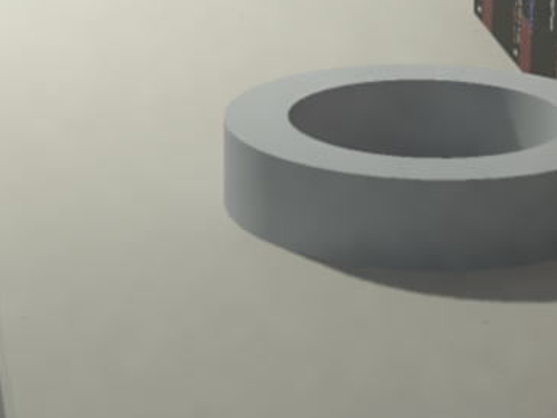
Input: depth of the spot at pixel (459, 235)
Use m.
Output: 0.515
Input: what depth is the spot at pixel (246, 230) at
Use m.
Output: 0.546
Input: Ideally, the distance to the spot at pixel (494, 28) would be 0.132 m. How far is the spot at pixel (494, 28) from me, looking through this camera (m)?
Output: 0.739
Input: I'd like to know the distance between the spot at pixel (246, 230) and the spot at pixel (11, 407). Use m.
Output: 0.121
